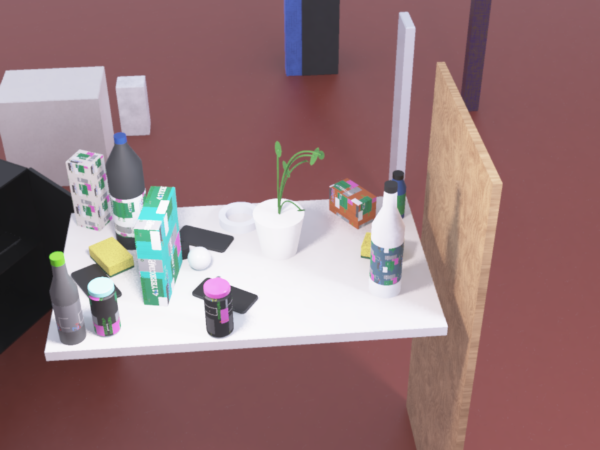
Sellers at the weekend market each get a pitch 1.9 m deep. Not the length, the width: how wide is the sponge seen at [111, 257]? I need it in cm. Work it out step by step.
Distance ~ 228.4 cm
Edge pixels: (100, 267), (122, 246)
Apparent span = sqrt((122 - 100)**2 + (267 - 246)**2) = 30 px
Focal length ~ 930 px
Real span = distance * apparent span / focal length = 228.4 * 30 / 930 = 7.4 cm
